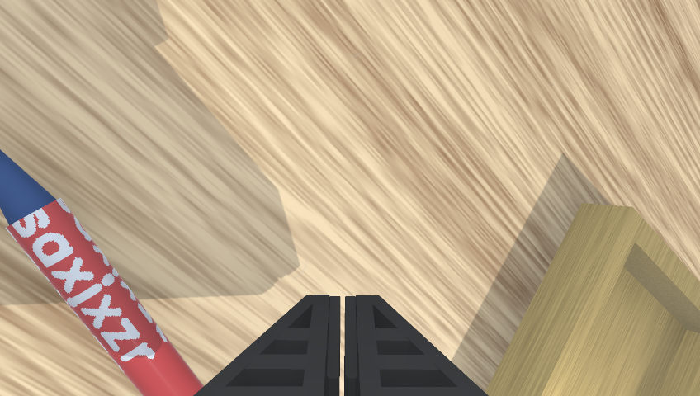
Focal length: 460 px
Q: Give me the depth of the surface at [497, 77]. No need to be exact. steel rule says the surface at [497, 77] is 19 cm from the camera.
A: 19 cm
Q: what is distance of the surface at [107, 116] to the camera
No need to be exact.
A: 13 cm
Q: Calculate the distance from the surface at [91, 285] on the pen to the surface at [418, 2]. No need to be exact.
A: 14 cm
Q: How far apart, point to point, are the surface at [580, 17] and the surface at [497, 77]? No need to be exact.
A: 6 cm
